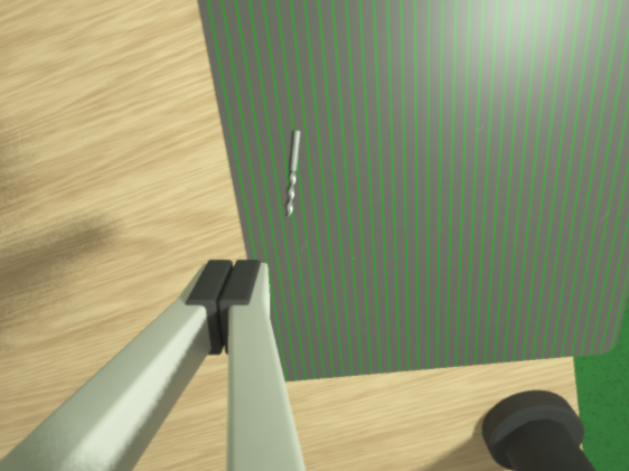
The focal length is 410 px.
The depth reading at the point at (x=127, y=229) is 32 cm.
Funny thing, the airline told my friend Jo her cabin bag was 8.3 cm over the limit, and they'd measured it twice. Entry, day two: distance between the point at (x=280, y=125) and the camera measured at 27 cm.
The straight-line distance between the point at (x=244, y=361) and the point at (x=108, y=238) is 26 cm.
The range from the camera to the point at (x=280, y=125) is 27 cm.
